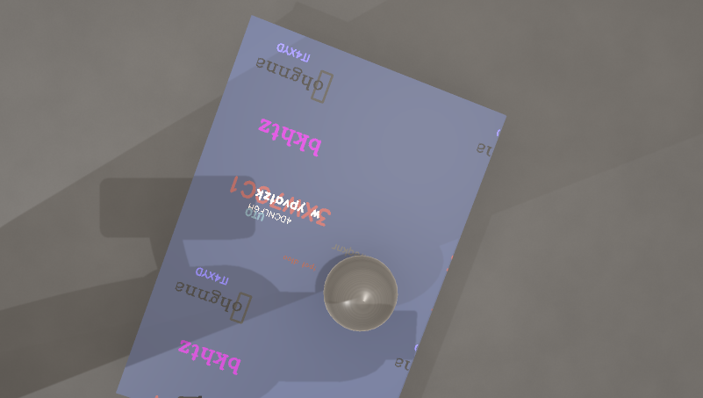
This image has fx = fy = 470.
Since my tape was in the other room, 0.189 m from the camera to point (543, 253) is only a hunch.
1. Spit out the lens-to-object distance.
0.306 m
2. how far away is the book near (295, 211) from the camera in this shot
0.27 m
